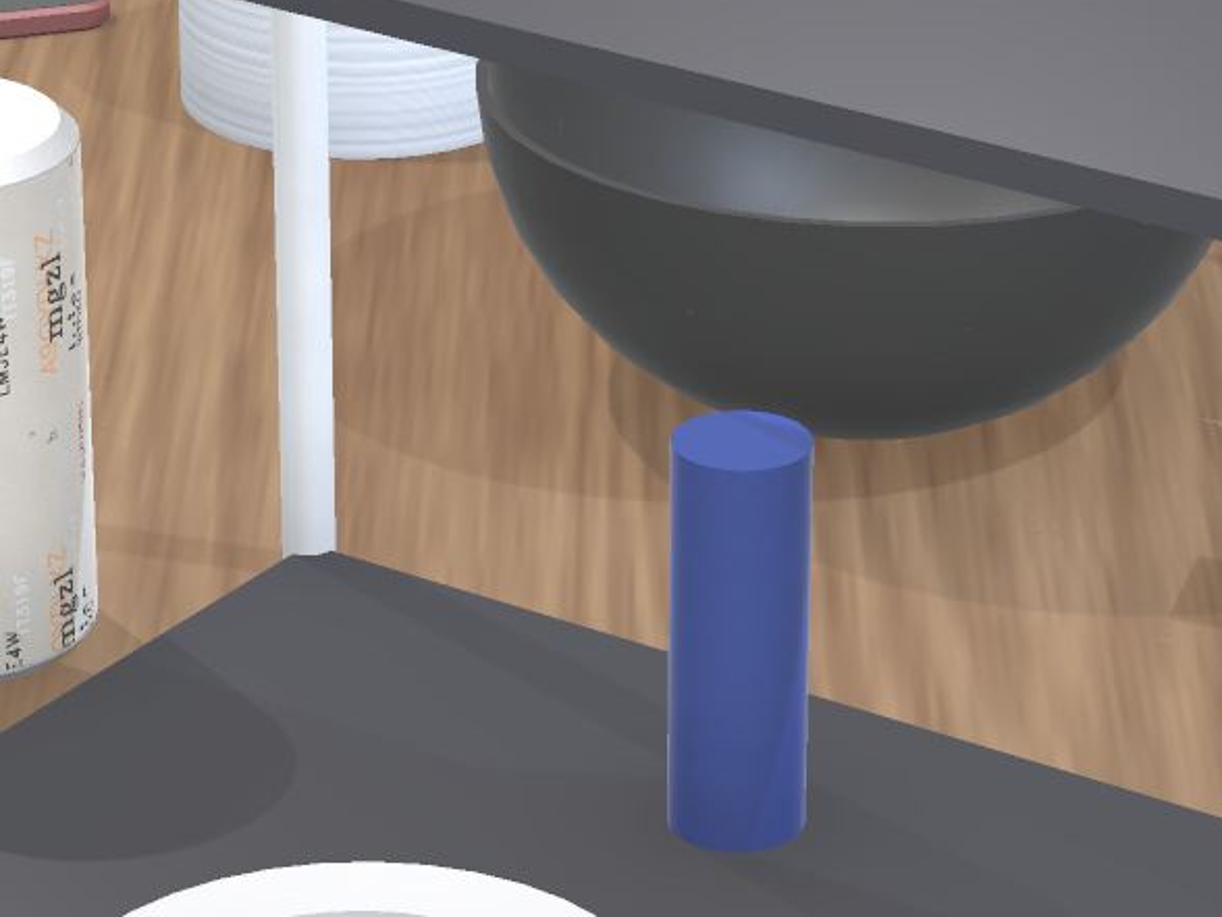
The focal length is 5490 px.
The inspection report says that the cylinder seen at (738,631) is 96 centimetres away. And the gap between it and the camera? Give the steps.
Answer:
Distance from the camera = 96.0 cm (given)
Answer: 96.0 cm
